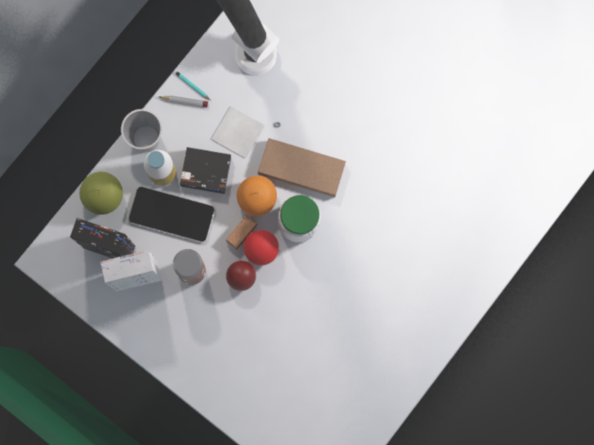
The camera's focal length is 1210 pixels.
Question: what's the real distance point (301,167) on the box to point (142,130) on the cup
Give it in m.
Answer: 0.32 metres

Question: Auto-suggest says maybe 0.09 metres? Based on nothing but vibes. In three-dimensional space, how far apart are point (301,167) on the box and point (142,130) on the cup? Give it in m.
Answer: 0.32 metres

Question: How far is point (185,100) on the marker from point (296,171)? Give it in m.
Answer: 0.25 metres

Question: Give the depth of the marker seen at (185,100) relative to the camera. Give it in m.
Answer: 2.31 metres

